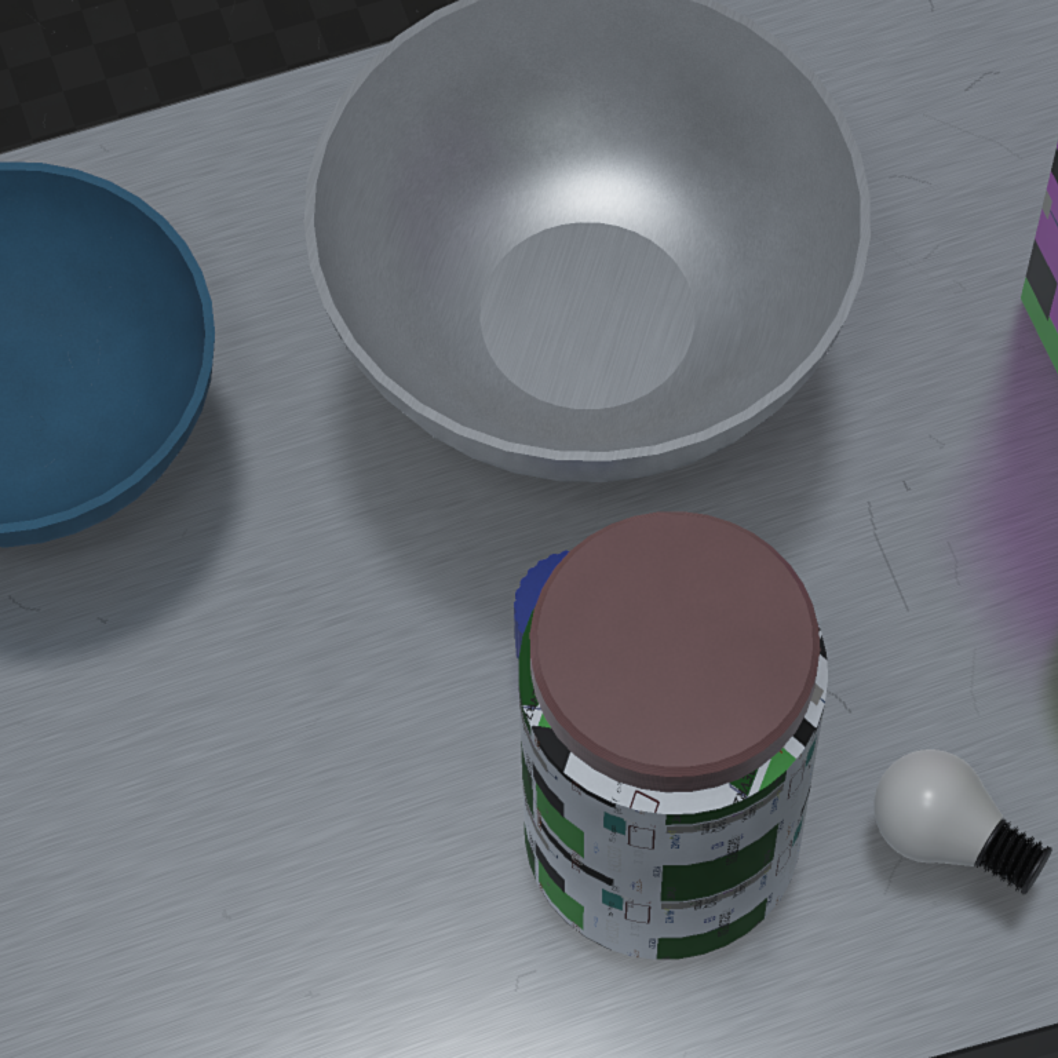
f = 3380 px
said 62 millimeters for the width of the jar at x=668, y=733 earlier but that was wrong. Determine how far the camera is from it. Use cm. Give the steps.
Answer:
True size ≈ 7.9 cm
Opposite edges: (521, 735), (818, 735)
Size in pixels = 818 - 521 = 297 px
Depth = focal length · true size / size in pixels = 3380 · 7.9 / 297 = 89.9 cm
